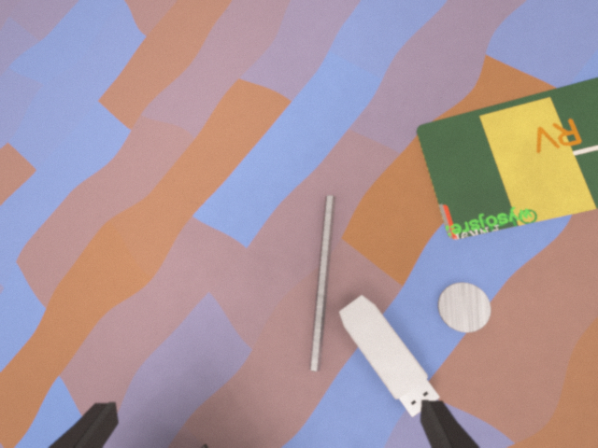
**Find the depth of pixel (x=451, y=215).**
152 mm

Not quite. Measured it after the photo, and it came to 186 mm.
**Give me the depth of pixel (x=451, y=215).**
186 mm

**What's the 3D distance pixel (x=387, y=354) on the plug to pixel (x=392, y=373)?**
9 mm

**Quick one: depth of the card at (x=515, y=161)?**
185 mm

